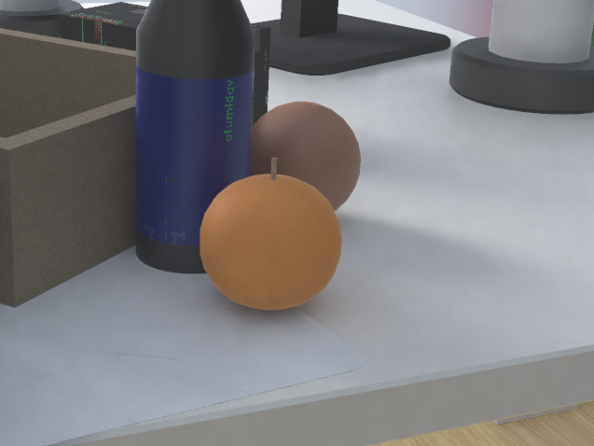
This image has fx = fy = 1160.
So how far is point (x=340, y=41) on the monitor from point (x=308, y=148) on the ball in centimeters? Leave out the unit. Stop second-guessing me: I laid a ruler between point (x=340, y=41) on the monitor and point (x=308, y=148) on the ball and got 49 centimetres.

49

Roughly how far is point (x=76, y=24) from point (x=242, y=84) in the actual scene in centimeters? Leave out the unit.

29.3

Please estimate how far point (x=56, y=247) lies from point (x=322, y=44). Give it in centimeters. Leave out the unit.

56.9

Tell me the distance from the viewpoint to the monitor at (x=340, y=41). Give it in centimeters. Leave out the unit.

108.2

